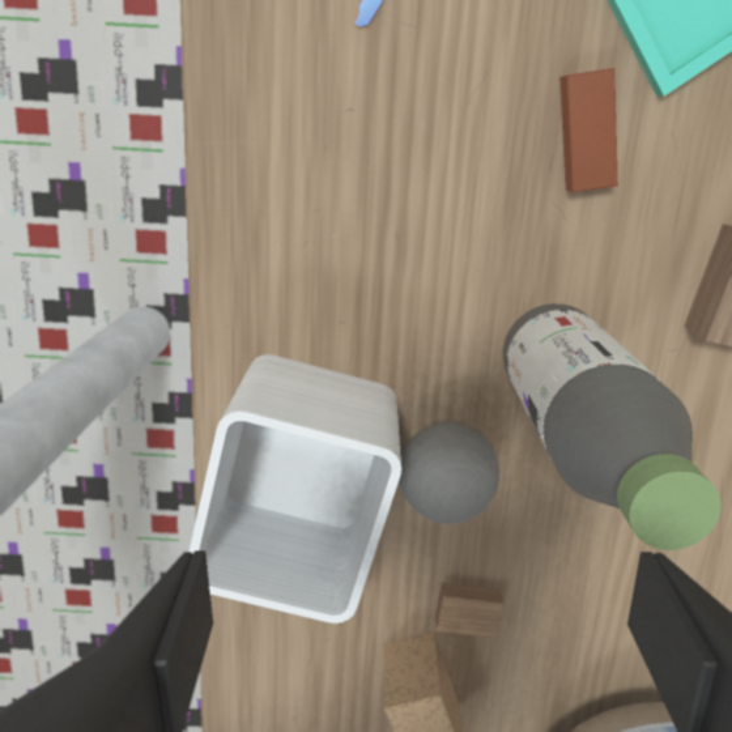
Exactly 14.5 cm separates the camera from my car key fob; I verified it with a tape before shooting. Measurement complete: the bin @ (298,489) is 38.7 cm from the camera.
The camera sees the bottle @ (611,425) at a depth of 23.6 cm.
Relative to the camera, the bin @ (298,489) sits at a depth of 38.7 cm.
